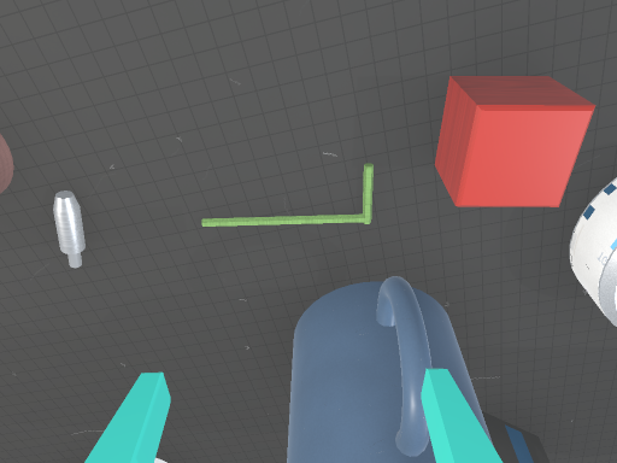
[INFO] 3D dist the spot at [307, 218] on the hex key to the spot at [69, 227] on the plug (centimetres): 10.6
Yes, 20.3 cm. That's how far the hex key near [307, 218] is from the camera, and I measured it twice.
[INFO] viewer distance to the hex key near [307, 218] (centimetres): 20.3
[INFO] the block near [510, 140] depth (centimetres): 14.5
